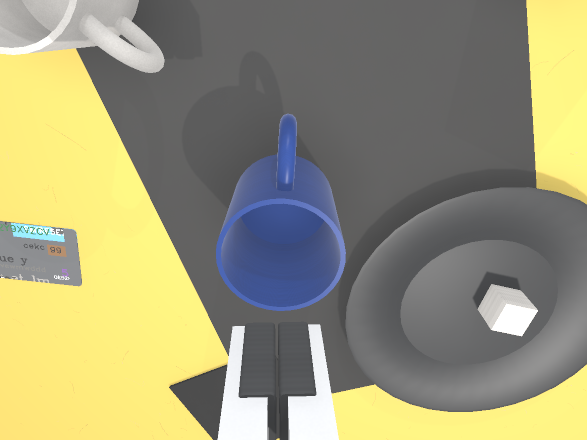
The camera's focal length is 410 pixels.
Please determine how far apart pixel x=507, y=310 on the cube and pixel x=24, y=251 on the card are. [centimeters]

38.4 centimetres

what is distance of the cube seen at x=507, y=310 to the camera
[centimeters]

31.6 centimetres

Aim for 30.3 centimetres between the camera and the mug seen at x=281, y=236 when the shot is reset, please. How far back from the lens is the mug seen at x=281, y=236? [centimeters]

31.7 centimetres

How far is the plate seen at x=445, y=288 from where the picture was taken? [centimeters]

33.8 centimetres

